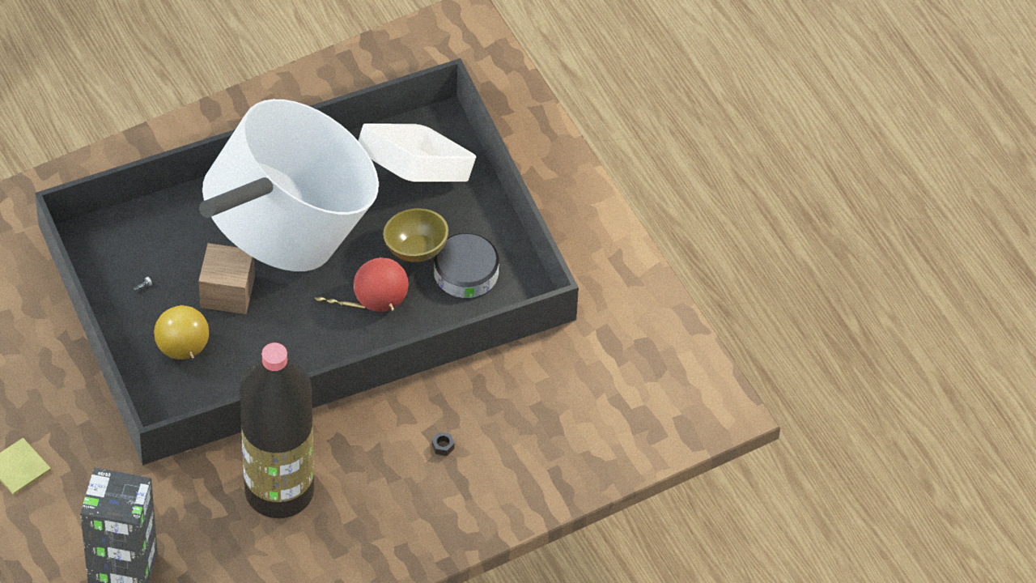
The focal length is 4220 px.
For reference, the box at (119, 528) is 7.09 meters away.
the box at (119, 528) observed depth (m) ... 7.09
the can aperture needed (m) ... 0.12
